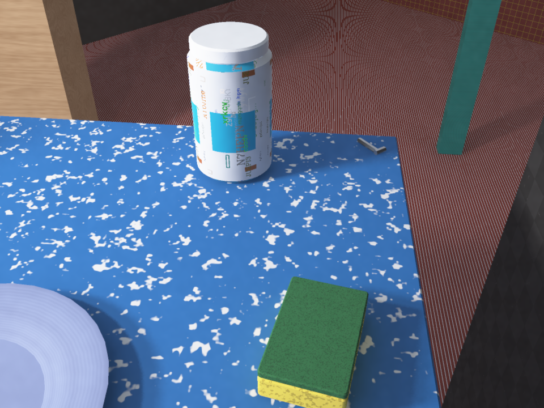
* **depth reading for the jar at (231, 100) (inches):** 20.5
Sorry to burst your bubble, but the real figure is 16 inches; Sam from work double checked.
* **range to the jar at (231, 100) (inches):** 16
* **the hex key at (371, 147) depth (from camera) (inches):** 19.6
